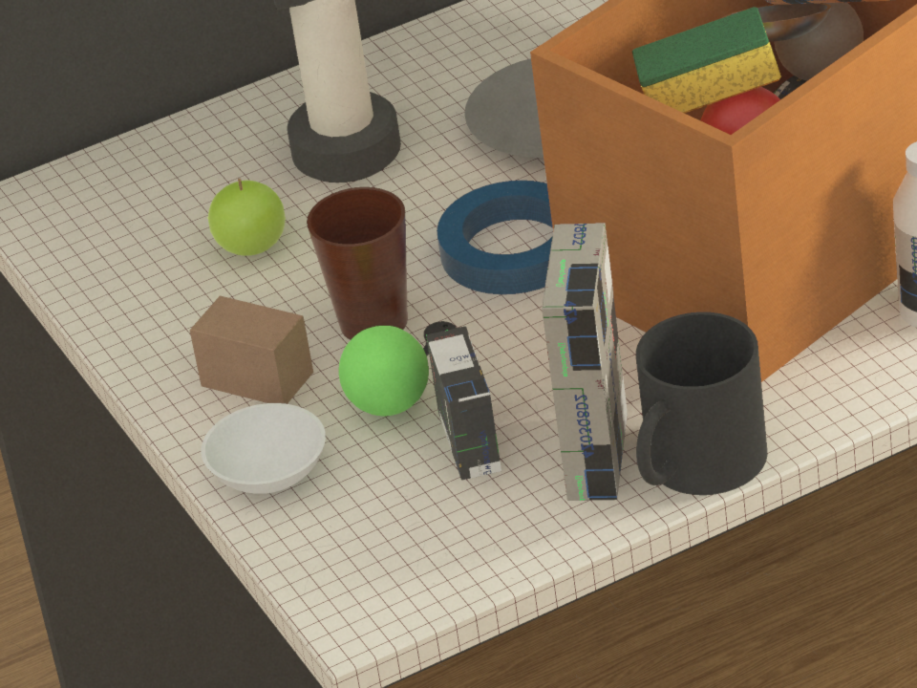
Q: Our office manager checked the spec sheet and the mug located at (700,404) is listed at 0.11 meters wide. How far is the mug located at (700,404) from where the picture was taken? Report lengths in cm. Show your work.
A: Physical span: about 11.0 cm (from the question)
Edges: (641, 403), (763, 402)
Apparent span = sqrt((763 - 641)^2 + (403 - 402)^2) = 122 px
Focal length: about 3800 px
Distance from the camera = focal length * physical span / apparent span = 3800 * 11.0 / 122 = 342.6 cm
